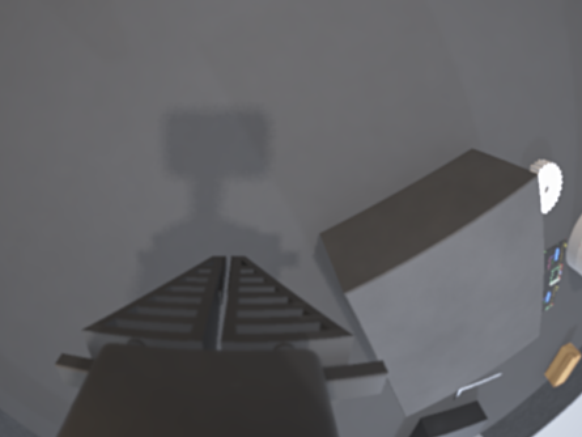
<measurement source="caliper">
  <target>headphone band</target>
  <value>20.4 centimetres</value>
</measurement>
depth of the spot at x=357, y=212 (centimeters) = 19.9
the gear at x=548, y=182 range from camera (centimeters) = 19.8
